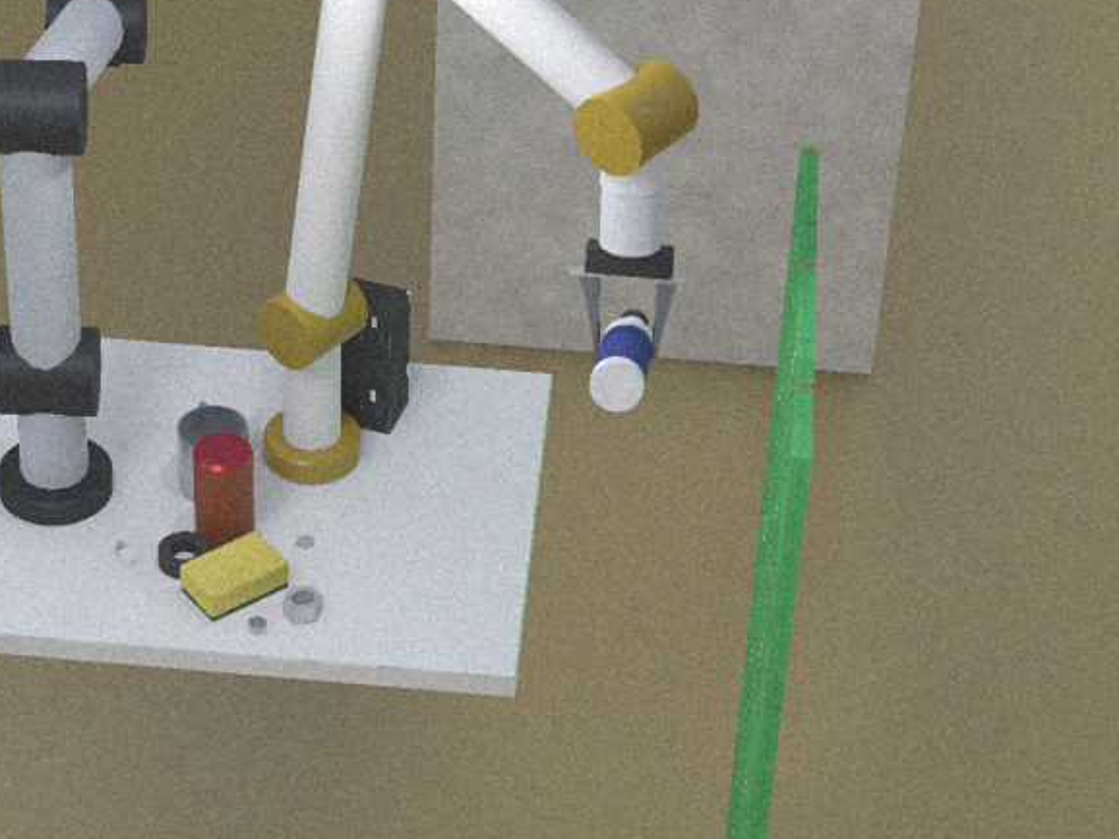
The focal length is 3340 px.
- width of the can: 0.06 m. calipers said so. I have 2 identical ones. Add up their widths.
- 0.12 m.
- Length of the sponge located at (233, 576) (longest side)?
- 0.1 m.
